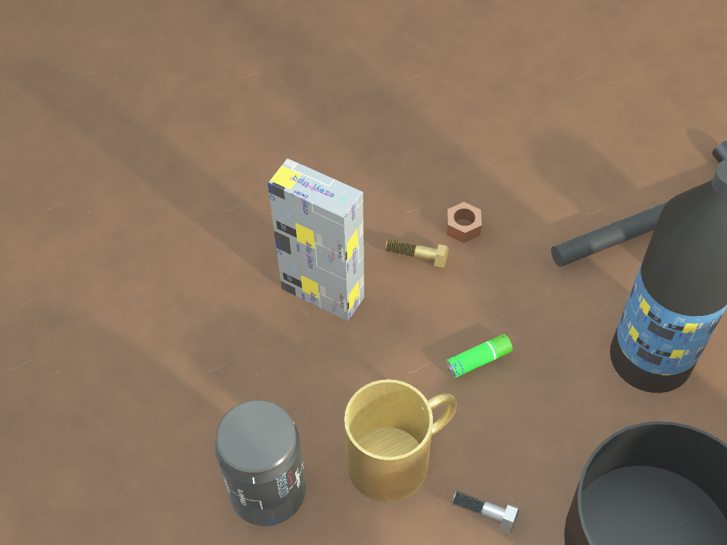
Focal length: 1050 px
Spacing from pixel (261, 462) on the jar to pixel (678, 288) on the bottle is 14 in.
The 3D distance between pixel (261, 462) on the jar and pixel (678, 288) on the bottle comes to 14 in.
